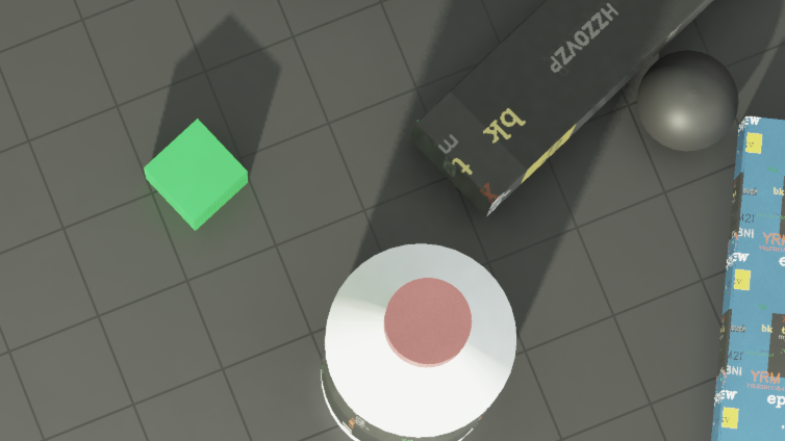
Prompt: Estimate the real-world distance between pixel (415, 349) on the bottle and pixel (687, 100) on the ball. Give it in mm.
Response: 217

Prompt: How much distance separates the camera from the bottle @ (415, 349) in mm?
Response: 1185

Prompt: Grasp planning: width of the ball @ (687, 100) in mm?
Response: 39

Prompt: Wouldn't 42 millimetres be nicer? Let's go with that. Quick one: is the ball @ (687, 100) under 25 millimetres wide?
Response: No

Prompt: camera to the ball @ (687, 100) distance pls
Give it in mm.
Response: 1346

